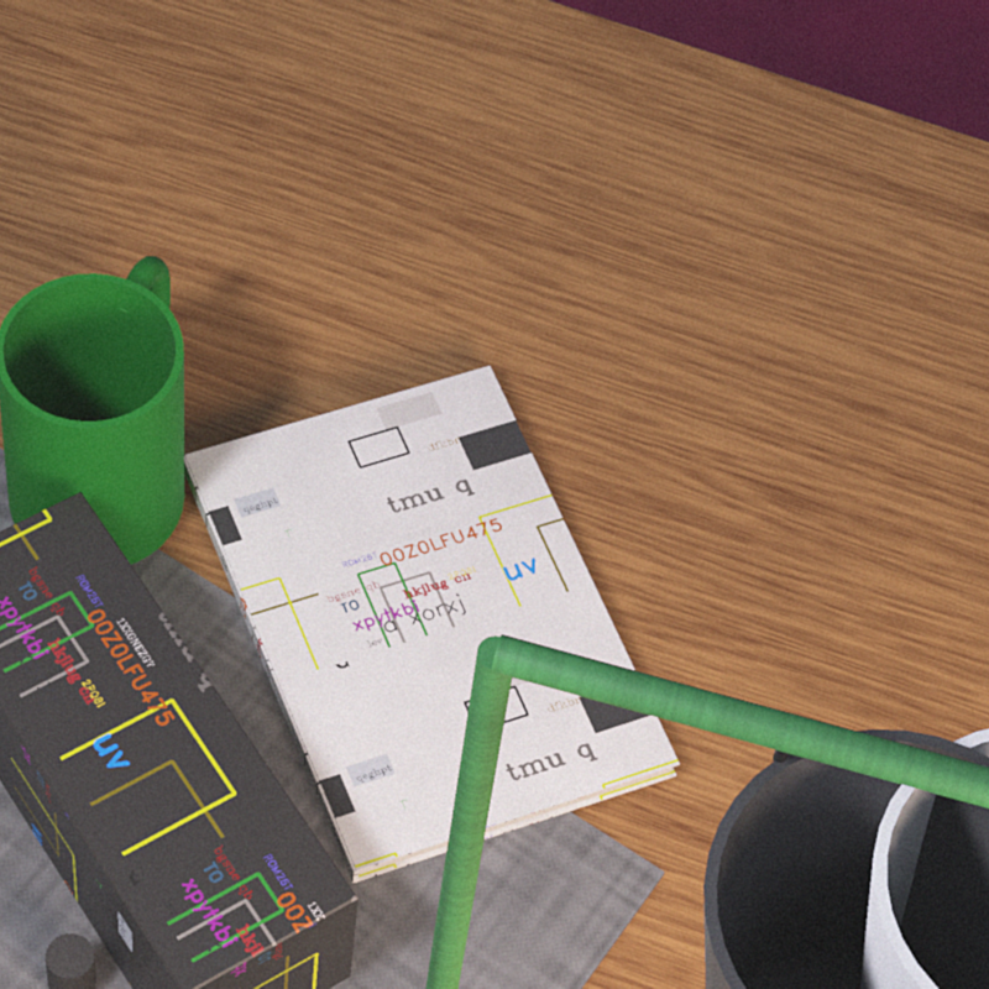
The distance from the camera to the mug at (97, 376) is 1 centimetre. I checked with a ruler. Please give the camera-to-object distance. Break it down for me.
1 centimetre can't be right, so I'll go by the picture.
True size: about 6.8 cm
Opposite edges: (2, 422), (183, 405)
Apparent size = sqrt((183 - 2)^2 + (422 - 405)^2) = 182 px
Focal length: about 3240 px
Depth = focal length * true size / apparent size = 3240 * 6.8 / 182 = 121.1 cm
